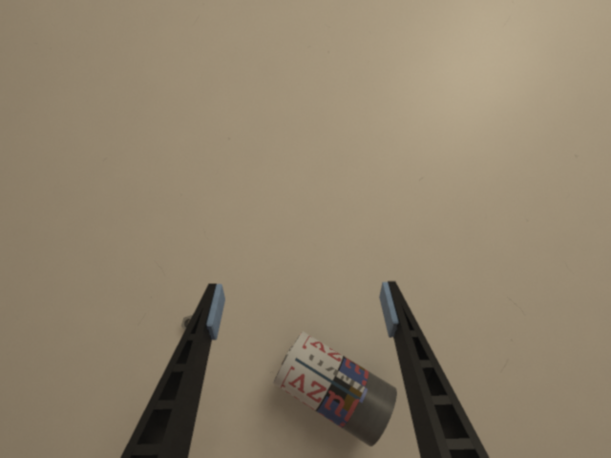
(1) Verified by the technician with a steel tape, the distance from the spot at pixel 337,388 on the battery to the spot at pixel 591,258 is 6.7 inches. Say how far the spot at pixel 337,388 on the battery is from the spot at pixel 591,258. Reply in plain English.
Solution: I get 6.7 inches.
